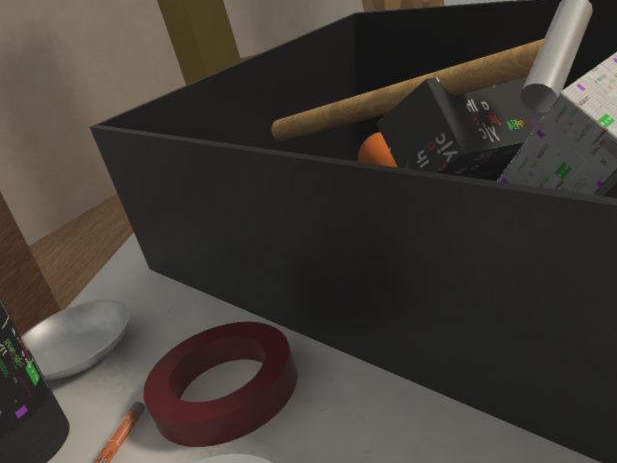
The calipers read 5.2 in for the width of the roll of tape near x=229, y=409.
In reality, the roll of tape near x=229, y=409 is 5.2 in wide.
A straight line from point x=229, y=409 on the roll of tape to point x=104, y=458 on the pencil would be 4.6 in long.
